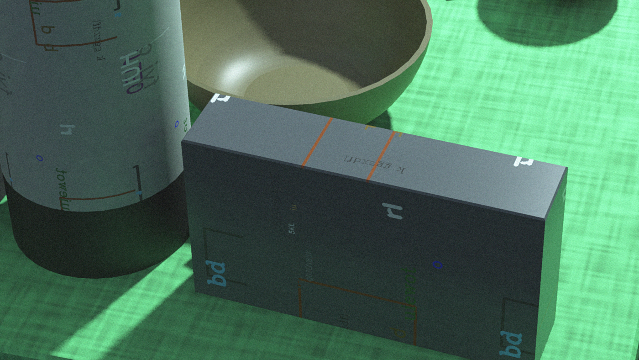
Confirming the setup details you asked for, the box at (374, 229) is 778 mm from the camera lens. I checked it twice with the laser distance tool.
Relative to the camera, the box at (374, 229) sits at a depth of 778 mm.
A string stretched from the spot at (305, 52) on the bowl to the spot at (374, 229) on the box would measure 236 mm.
